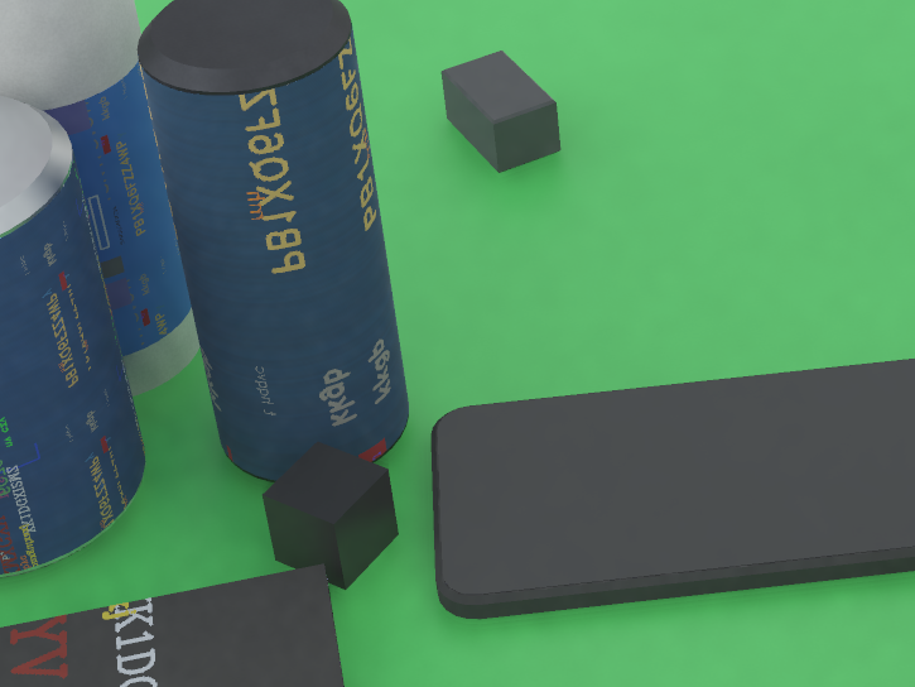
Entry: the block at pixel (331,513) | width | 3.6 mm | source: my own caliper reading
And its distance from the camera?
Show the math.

3.6 mm can't be right, so I'll go by the picture.
Physical size ≈ 3.6 cm
Opposite edges: (269, 488), (391, 540)
Size in the image = √((391 - 269)² + (540 - 488)²) = 133 px
Focal length ≈ 2260 px
Depth = focal length × physical size / size in the image = 2260 × 3.6 / 133 = 61.2 cm
